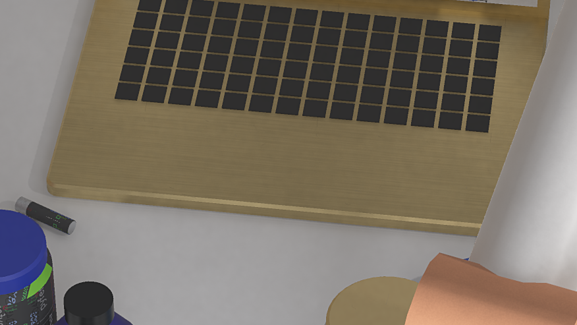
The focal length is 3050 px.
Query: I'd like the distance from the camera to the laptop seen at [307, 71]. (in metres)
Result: 2.16 m.
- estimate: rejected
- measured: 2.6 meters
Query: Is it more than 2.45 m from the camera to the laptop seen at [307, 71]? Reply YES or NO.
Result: YES.
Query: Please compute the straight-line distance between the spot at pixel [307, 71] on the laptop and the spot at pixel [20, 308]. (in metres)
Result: 0.47 m.
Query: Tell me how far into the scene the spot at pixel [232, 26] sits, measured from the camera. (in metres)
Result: 2.64 m.
